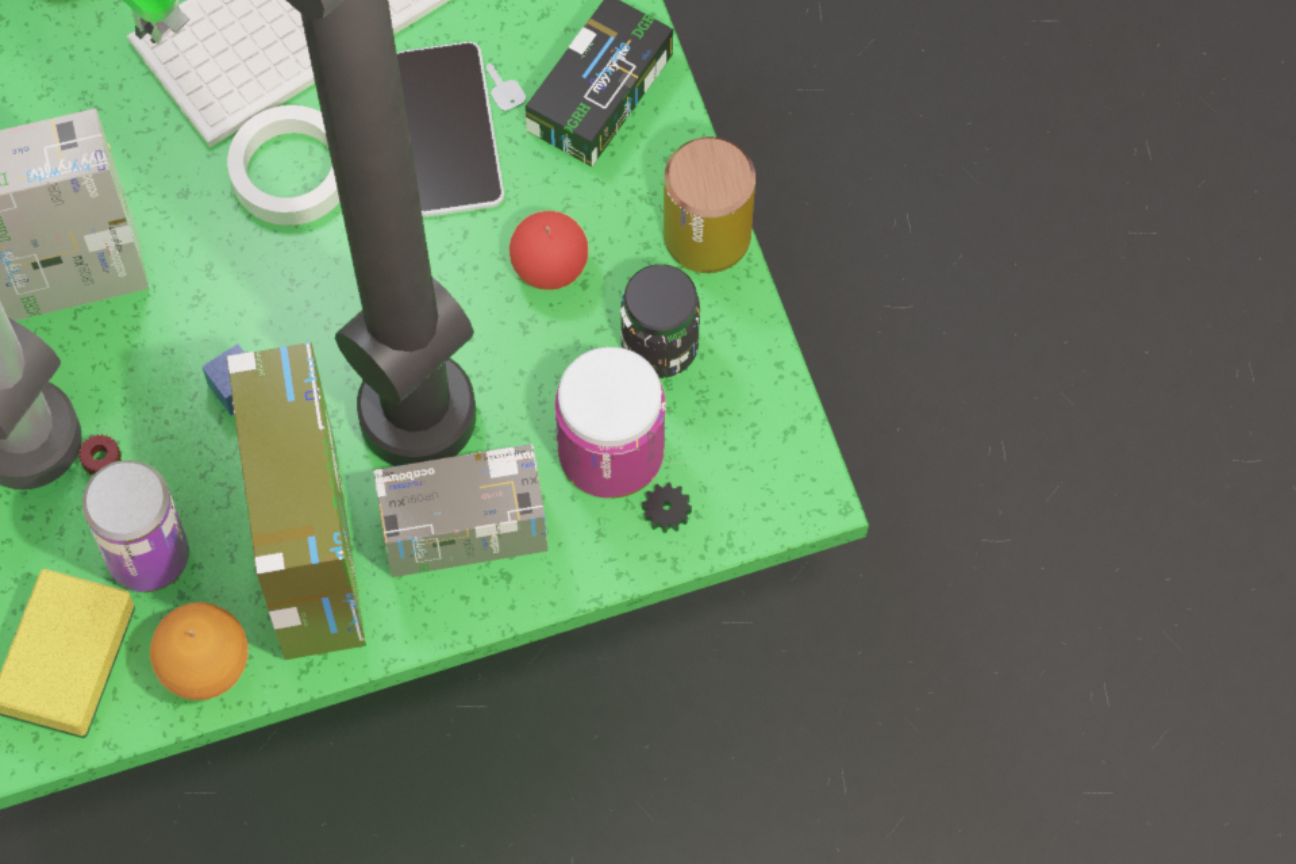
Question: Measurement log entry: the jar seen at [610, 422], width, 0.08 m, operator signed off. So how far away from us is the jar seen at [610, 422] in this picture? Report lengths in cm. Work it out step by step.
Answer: True size: about 8.0 cm (as stated)
Edge pixels: (556, 423), (664, 423)
Apparent size = 664 - 556 = 108 px
Focal length: about 2970 px
Distance = focal length * true size / apparent size = 2970 * 8.0 / 108 = 220.0 cm
